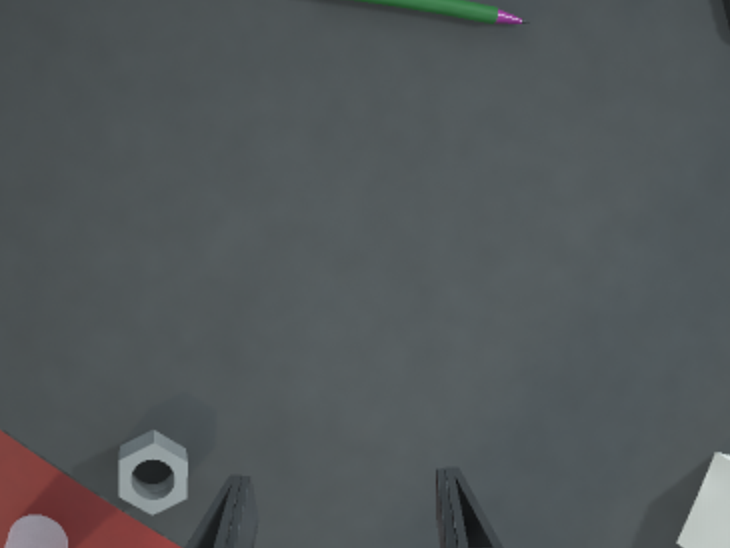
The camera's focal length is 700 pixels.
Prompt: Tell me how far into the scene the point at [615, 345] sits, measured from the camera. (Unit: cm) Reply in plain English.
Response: About 30.9 centimetres.

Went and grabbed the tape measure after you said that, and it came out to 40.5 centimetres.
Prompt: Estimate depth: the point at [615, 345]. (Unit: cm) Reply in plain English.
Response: The depth is 40.5 centimetres.

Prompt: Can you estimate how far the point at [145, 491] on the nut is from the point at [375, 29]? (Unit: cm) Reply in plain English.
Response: It comes to 25.3 centimetres.

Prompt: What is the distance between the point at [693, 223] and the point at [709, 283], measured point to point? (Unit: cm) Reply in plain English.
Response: Straight line: 4.4 centimetres.

